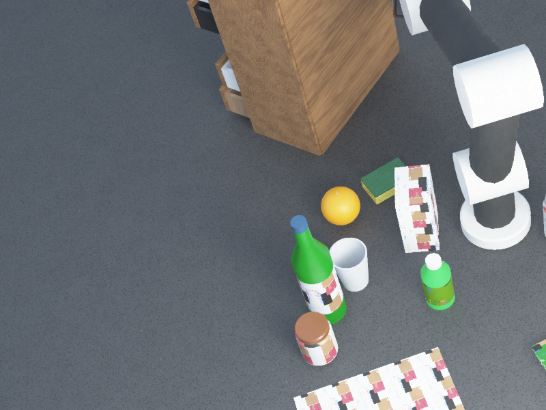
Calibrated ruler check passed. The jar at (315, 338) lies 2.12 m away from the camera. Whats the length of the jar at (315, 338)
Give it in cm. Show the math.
Distance from the camera ≈ 212.0 cm, as given
Opposite edges: (307, 313), (324, 364)
Size in the image = √((324 - 307)² + (364 - 313)²) = 54 px
Focal length ≈ 1090 px
Real size = distance from the camera × size in the image / focal length = 212.0 × 54 / 1090 = 10.5 cm
